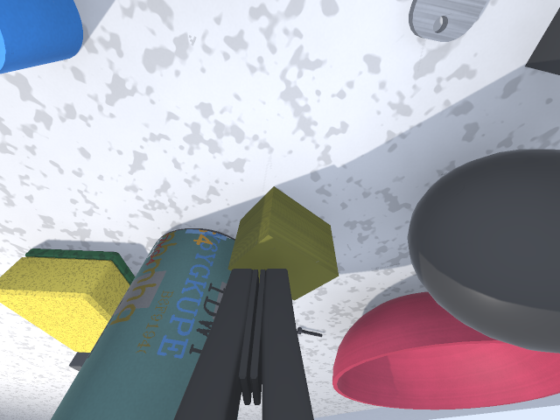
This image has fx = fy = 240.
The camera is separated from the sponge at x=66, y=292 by 13cm.
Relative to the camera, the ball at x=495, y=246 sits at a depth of 6.3cm.
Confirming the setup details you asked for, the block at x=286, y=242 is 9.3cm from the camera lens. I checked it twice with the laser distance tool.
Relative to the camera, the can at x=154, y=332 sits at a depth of 8.7cm.
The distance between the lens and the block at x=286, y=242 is 9.3cm.
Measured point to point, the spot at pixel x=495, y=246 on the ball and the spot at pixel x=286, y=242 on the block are 6.3cm apart.
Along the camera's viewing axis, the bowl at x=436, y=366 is 20.3cm out.
